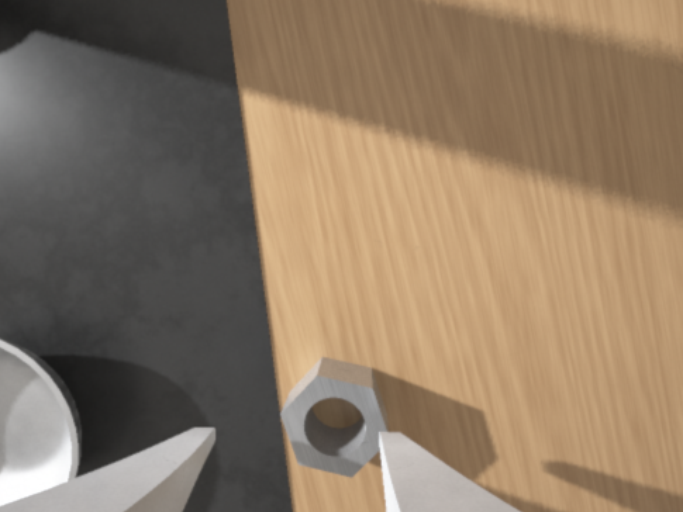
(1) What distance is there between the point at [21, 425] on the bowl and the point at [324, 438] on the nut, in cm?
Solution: 14.4 centimeters
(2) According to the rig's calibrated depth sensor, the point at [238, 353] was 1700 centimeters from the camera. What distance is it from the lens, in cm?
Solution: It looks closer to 17 centimeters, so I'd double-check that 1700 centimeters.
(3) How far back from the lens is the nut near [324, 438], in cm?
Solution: 16.2 centimeters
